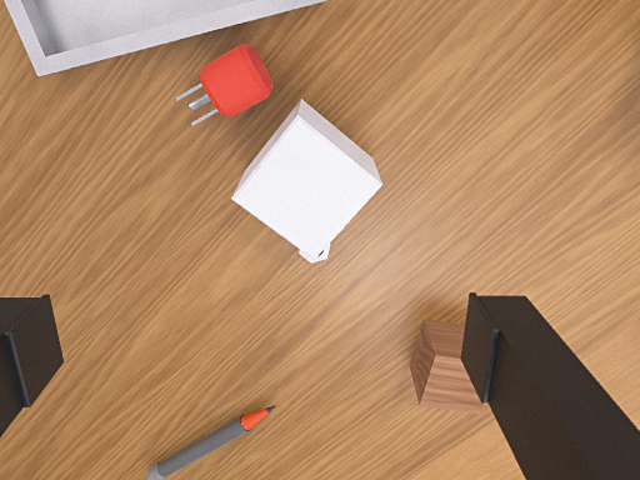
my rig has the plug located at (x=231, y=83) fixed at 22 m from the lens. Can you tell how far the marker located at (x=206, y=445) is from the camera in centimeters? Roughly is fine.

34 cm

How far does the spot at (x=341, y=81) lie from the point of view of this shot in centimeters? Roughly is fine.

25 cm

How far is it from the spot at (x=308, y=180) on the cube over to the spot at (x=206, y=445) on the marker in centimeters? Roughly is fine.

21 cm

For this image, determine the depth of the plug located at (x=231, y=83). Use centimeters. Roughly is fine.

About 22 cm, going by the photo. Is 22 m a typo?

